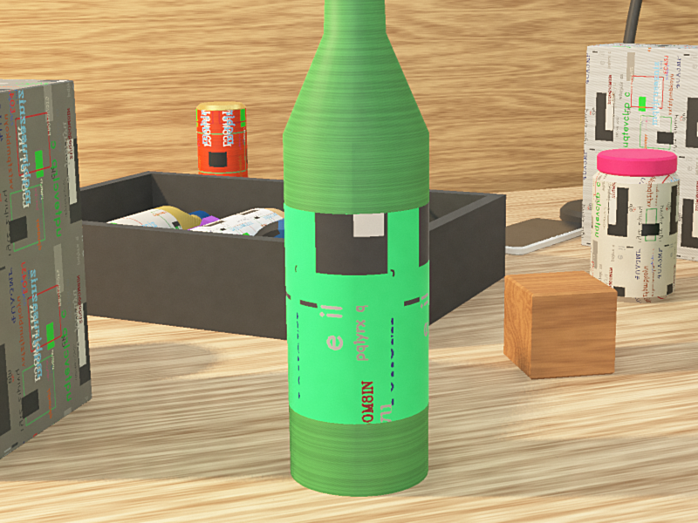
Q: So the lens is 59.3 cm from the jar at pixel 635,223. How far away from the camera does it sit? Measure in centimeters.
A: 59.3
